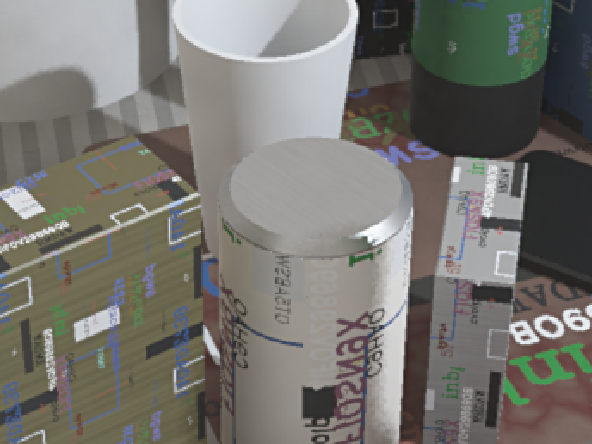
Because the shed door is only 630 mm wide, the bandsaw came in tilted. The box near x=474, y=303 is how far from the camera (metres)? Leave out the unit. 0.691
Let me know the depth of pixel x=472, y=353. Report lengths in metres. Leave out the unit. 0.705
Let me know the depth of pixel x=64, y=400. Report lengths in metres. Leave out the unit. 0.61
